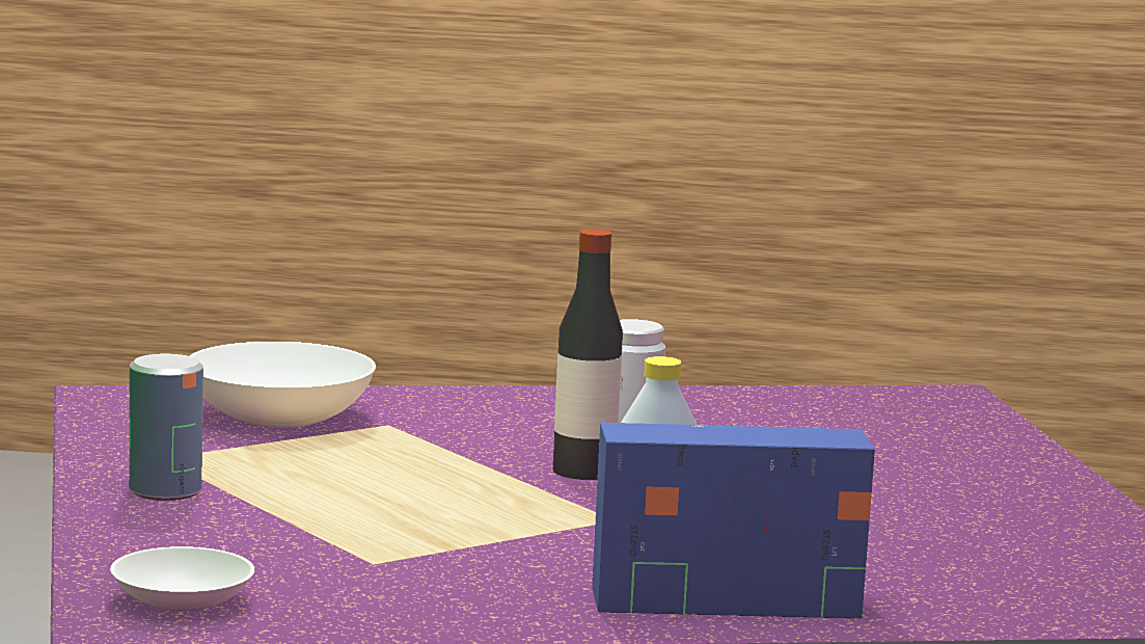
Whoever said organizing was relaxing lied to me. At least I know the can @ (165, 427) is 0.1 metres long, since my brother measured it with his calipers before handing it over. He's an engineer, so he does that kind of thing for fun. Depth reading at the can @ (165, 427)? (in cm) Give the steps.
Real size ≈ 10.0 cm (as stated)
Endpoints: (165, 500), (166, 354)
Apparent size = √((166 - 165)² + (500 - 354)²) = 146 px
Focal length ≈ 2720 px
Depth = focal length × real size / apparent size = 2720 × 10.0 / 146 = 186.3 cm
